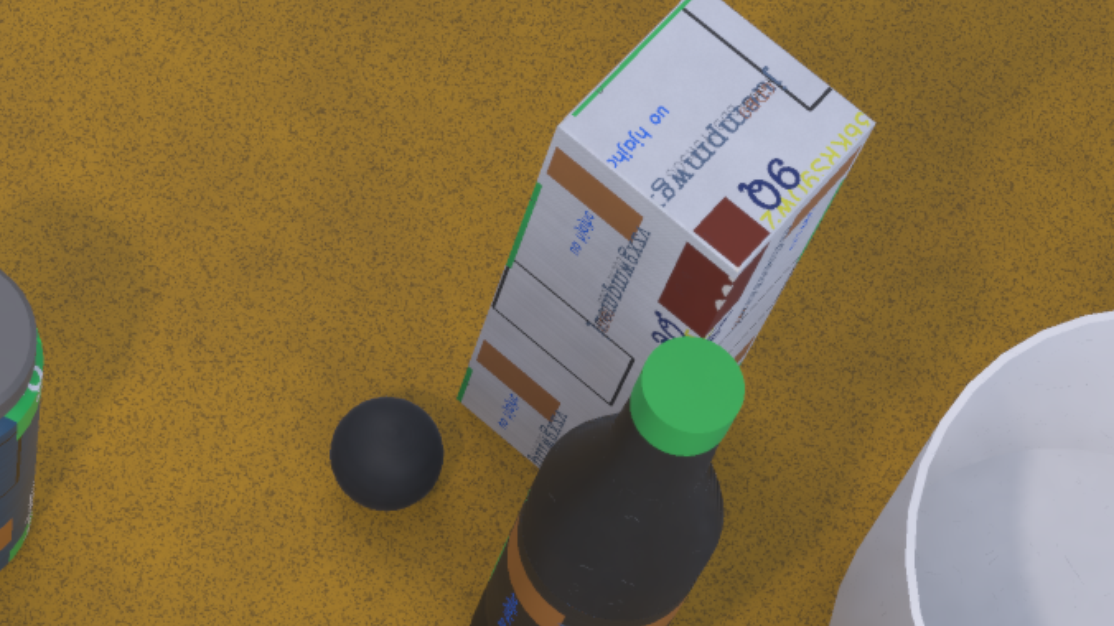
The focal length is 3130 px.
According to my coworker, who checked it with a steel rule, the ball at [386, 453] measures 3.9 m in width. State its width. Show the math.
3.9 m can't be right, so I'll go by the picture.
Distance from the camera ≈ 108.2 cm
Edges: (330, 453), (442, 453)
Span in the image = 442 − 330 = 112 px
True span = distance from the camera × span in the image ÷ focal length = 108.2 × 112 ÷ 3130 = 3.9 cm
